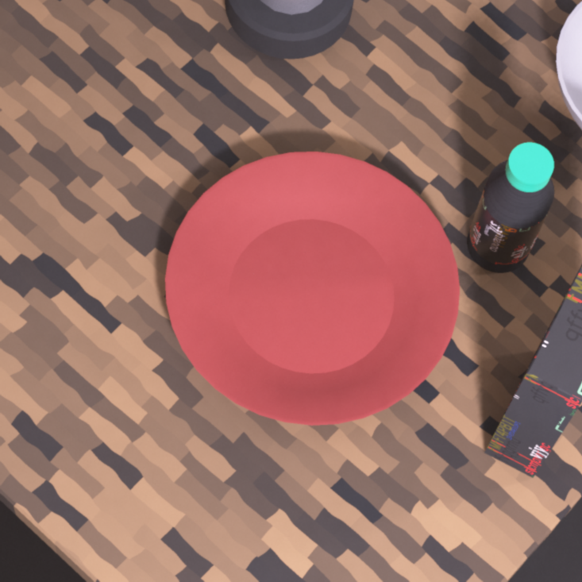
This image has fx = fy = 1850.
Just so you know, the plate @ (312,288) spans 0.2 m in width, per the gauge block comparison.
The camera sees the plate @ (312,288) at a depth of 1.28 m.
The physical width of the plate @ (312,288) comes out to 0.2 m.
